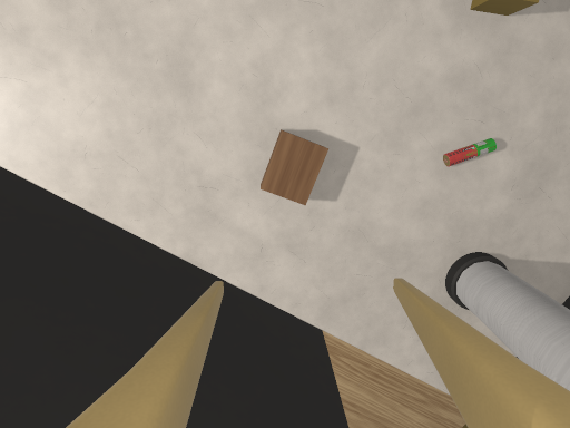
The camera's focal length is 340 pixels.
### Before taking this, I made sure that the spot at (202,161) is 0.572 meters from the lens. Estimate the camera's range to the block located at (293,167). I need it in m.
0.537

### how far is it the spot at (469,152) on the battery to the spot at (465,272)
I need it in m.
0.219

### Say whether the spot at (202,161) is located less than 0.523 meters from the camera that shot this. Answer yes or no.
no

